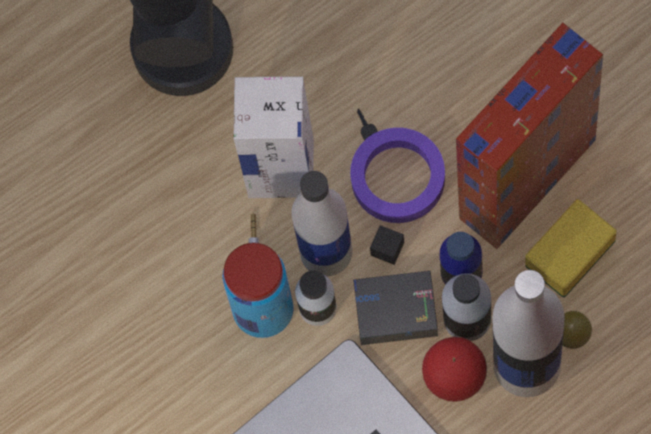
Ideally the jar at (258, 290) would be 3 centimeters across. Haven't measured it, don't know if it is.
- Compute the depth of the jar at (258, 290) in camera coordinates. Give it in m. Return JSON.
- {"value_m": 3.16}
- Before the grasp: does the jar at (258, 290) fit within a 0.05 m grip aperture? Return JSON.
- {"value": false}
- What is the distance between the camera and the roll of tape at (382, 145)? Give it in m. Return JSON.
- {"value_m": 3.35}
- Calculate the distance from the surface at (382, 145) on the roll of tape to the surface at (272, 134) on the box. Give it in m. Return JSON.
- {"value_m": 0.21}
